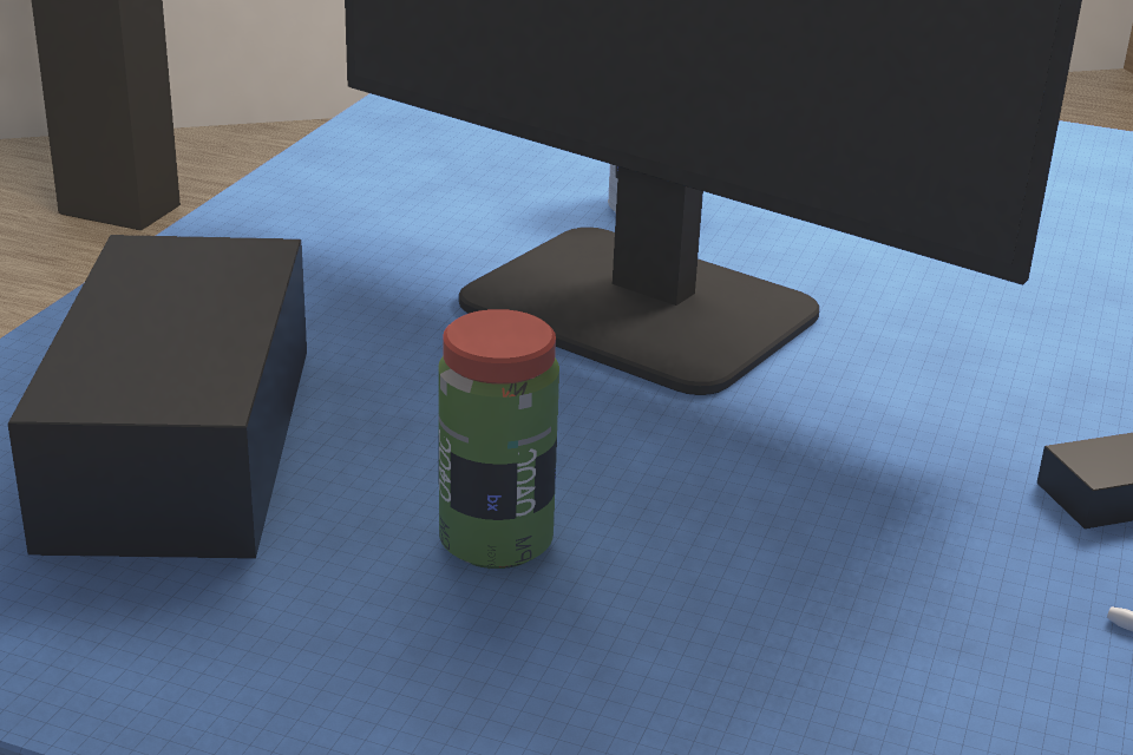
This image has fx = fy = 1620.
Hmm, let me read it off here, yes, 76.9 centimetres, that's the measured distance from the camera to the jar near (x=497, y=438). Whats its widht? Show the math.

Depth ≈ 76.9 cm (given)
Edges: (439, 438), (556, 438)
Apparent span = 556 − 439 = 117 px
Real span = depth × apparent span ÷ focal length = 76.9 × 117 ÷ 1620 = 5.6 cm
